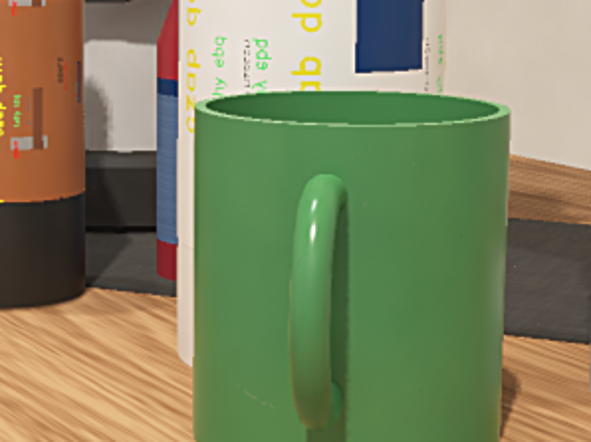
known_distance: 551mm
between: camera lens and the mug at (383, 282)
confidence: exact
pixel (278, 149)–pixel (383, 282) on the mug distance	53mm.
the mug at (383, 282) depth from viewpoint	551mm.
